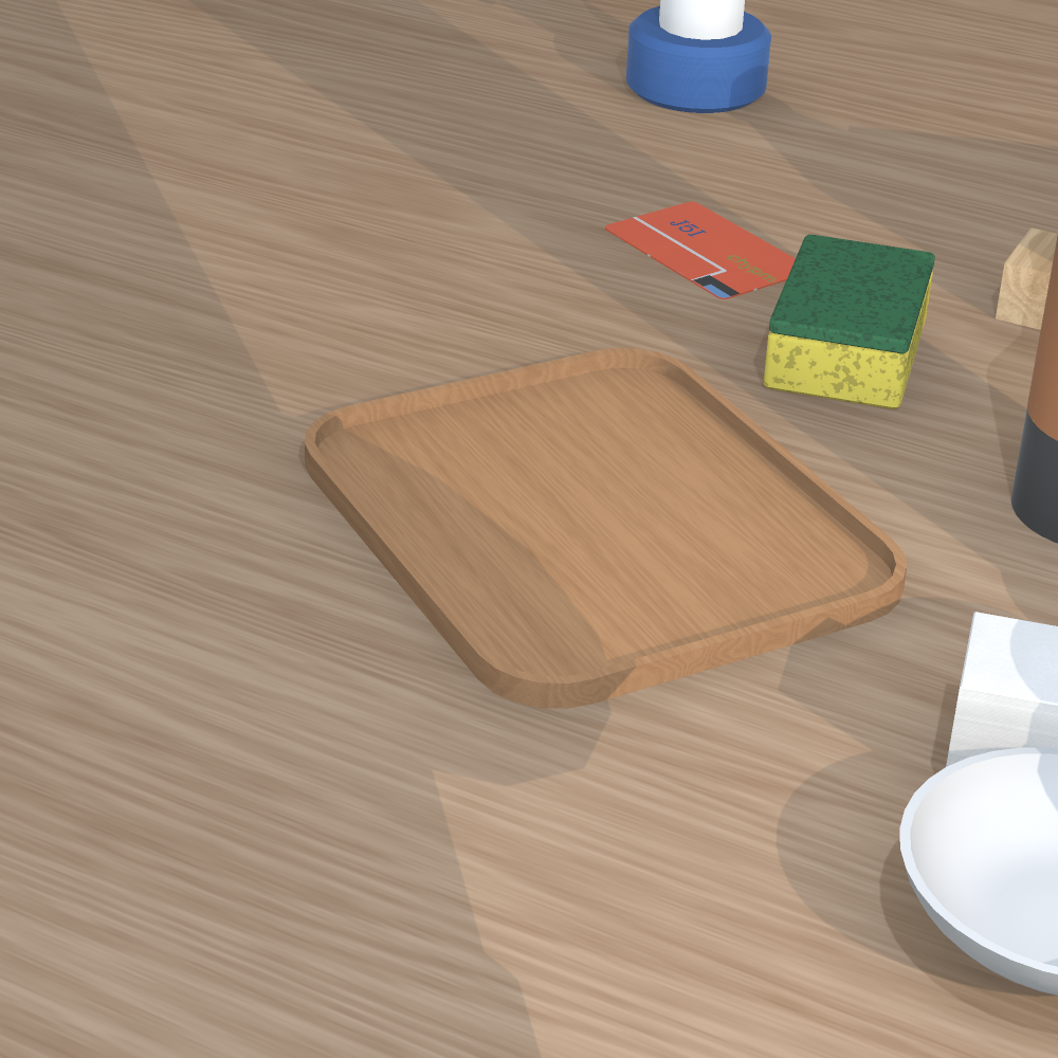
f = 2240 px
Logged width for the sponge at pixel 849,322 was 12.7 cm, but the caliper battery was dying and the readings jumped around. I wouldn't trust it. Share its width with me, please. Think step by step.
Distance ≈ 89.7 cm
Edge pixels: (775, 308), (921, 332)
Span in the image = √((921 - 775)² + (332 - 308)²) = 148 px
Actual span = distance × span in the image / focal length = 89.7 × 148 / 2240 = 5.9 cm
